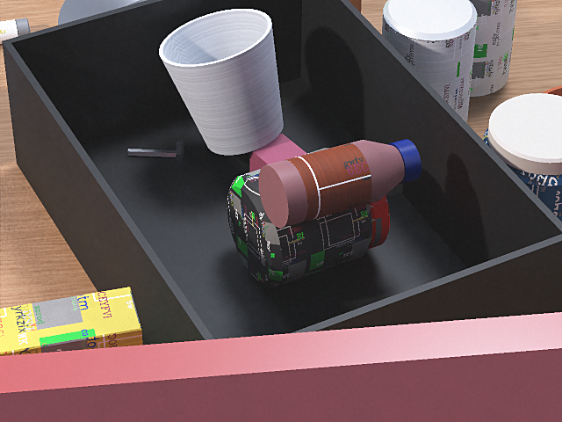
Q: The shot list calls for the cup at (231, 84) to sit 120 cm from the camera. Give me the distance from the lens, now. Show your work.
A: True span ≈ 7.7 cm
Edges: (185, 104), (275, 59)
Apparent span = √((275 − 185)² + (104 − 59)²) = 101 px
Focal length ≈ 1750 px
Distance = focal length × true span ÷ apparent span = 1750 × 7.7 ÷ 101 = 133.4 cm
